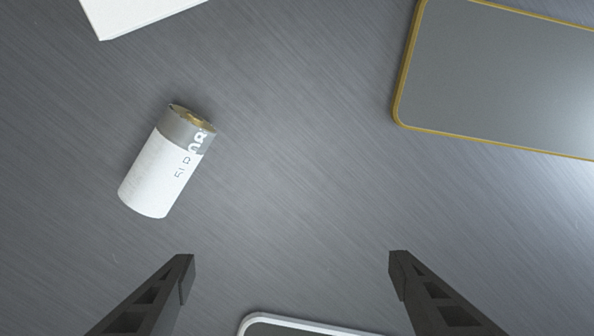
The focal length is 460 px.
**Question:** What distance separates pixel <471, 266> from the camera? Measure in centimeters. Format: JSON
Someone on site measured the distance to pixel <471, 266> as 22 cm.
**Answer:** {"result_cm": 22}

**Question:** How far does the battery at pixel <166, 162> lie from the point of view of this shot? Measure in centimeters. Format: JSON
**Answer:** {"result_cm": 16.2}

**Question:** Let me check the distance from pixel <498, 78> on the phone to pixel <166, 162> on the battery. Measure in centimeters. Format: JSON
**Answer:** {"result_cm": 13.5}

